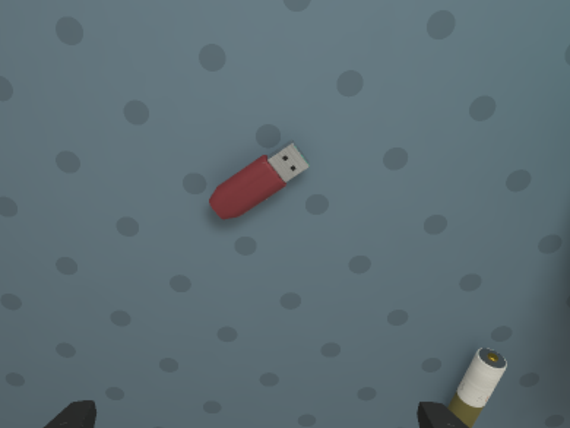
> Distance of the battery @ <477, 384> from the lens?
Roughly 267mm.
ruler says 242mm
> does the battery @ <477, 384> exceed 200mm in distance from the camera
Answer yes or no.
Yes.
